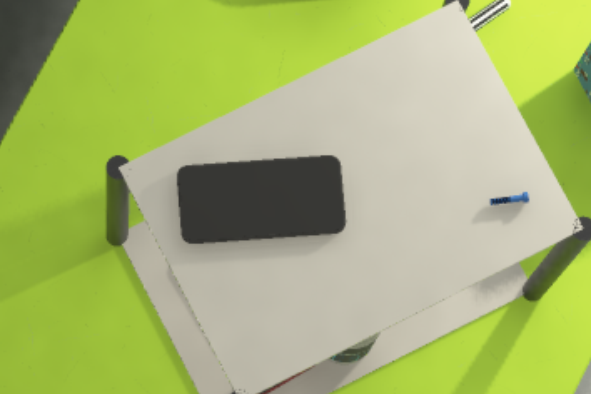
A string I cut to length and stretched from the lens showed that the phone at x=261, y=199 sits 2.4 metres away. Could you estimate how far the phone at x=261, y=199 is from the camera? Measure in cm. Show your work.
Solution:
Distance ≈ 240.0 cm (your figure)
There's nothing to calculate: the depth is 240.0 cm.
